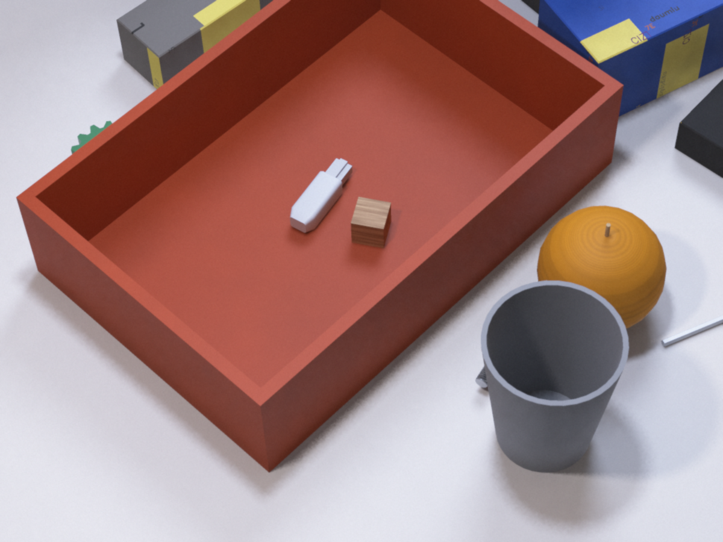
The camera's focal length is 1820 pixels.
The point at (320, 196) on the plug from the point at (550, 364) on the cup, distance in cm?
18.3 cm.
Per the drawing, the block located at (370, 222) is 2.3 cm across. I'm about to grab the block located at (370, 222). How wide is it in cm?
2.3 cm.
